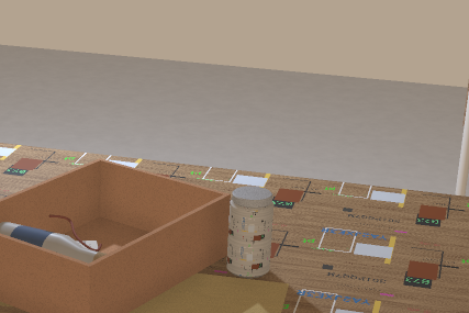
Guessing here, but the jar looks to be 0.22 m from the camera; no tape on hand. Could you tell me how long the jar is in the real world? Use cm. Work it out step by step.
Distance from the camera ≈ 204.5 cm
Edge pixels: (247, 277), (252, 187)
Apparent size = √((252 - 247)² + (277 - 187)²) = 90 px
Focal length ≈ 1180 px
Real size = distance from the camera × apparent size / focal length = 204.5 × 90 / 1180 = 15.6 cm
